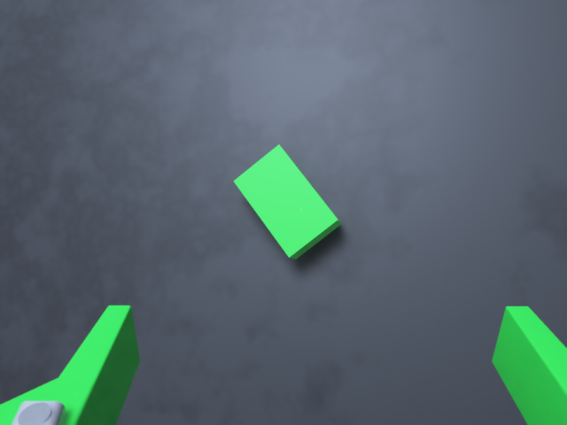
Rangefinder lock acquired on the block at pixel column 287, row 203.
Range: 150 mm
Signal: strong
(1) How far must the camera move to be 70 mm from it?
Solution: 80 mm.
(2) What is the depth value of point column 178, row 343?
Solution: 162 mm.
